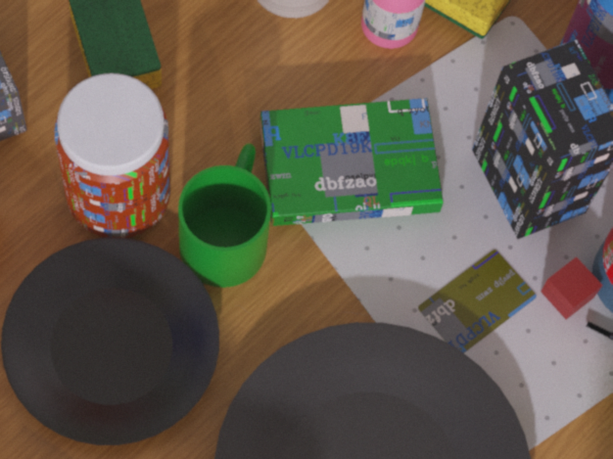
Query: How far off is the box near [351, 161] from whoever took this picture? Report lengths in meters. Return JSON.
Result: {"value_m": 1.4}
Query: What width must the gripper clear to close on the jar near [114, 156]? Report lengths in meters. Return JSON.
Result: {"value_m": 0.08}
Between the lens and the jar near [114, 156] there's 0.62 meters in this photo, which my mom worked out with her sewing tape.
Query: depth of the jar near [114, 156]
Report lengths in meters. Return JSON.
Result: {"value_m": 0.62}
